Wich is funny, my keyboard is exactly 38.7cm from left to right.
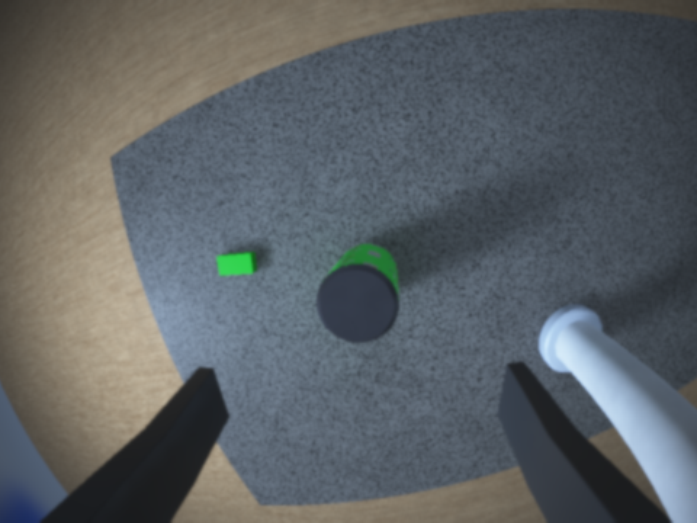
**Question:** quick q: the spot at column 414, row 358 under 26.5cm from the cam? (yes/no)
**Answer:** no

